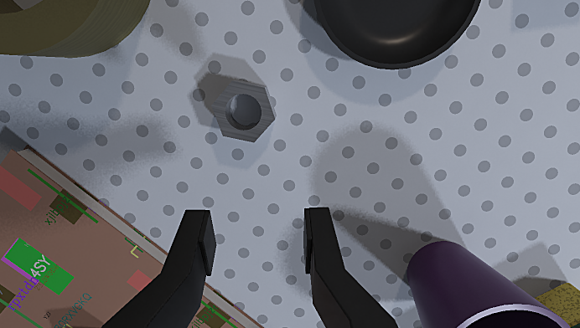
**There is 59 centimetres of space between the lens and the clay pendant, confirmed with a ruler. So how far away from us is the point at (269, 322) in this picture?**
25.6 centimetres

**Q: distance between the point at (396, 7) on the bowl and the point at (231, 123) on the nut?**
11.4 centimetres

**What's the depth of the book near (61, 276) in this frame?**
23.1 centimetres

